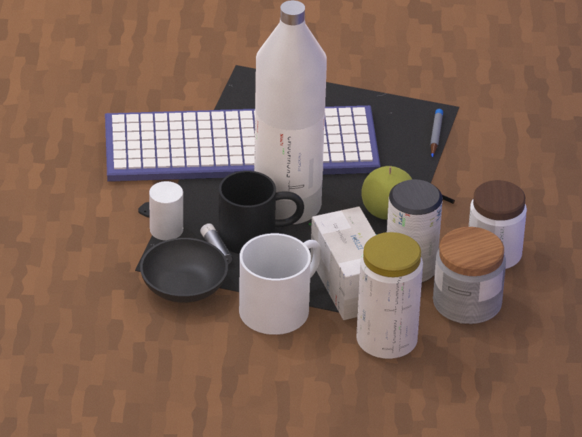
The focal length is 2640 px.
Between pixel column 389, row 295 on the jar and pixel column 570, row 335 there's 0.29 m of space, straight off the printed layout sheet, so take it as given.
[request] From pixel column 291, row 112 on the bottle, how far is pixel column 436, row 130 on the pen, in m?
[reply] 0.36 m
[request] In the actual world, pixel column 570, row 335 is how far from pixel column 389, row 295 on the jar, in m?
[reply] 0.29 m
